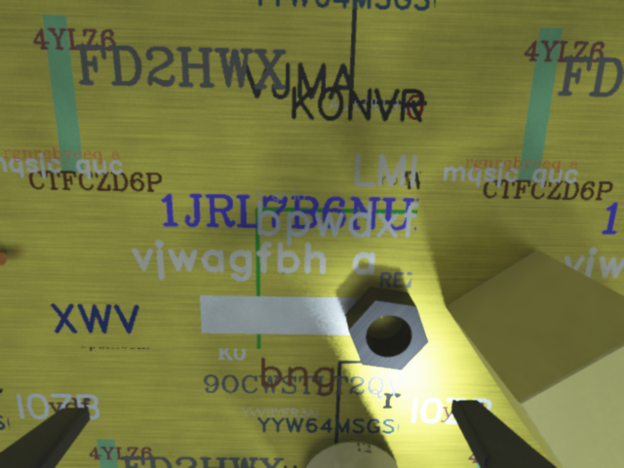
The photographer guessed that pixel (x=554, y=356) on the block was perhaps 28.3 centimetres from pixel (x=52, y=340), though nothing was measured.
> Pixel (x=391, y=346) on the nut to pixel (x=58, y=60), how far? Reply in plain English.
Just about 19.1 centimetres.
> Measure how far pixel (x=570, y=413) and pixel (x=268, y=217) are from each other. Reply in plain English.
Roughly 13.3 centimetres in a straight line.
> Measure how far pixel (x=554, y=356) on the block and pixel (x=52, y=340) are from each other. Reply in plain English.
21.8 centimetres
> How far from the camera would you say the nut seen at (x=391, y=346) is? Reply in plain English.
It's 19.7 centimetres away.
